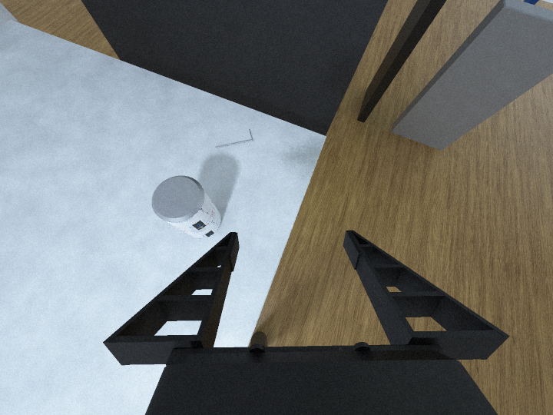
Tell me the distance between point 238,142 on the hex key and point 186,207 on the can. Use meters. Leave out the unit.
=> 0.23
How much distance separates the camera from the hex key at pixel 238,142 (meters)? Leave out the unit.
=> 0.424
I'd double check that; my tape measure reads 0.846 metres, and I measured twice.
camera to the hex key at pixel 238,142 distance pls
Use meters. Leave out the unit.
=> 0.846
